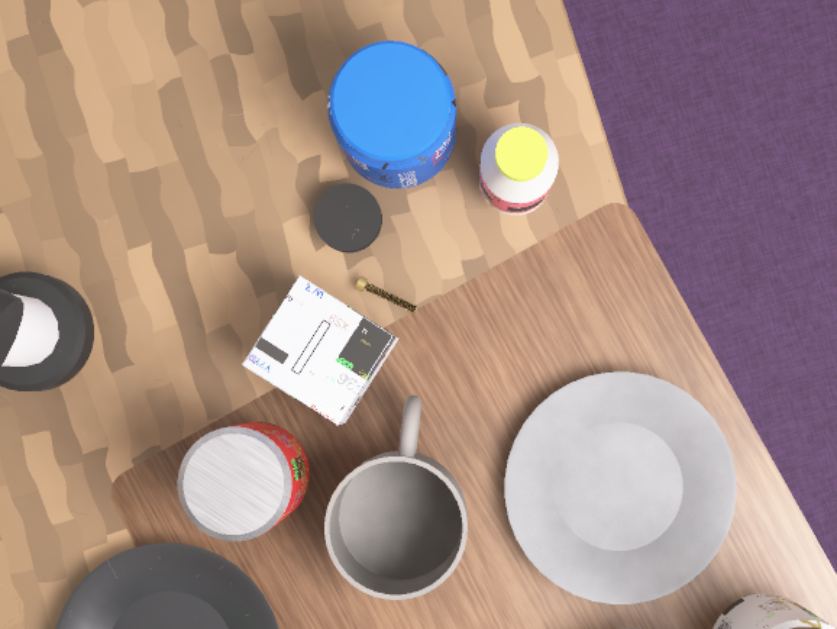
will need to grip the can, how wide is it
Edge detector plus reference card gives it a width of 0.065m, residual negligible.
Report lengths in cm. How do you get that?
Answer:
Actual span = 6.5 cm (as stated)
Answer: 6.5 cm
